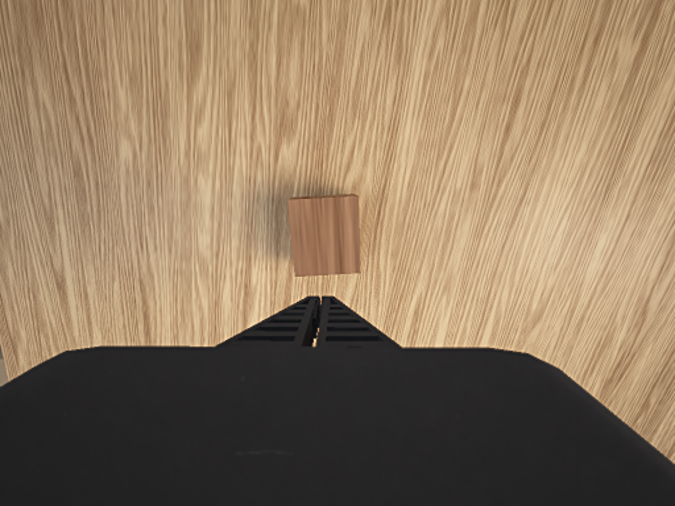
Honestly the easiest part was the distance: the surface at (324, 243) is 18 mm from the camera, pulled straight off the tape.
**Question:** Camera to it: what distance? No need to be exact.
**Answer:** 18 mm can't be right. It looks like about 18 cm.

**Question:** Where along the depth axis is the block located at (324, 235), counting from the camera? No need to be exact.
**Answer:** around 18 cm

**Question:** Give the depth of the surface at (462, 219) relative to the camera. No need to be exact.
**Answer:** around 22 cm

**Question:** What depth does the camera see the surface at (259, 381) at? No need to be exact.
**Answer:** around 5 cm

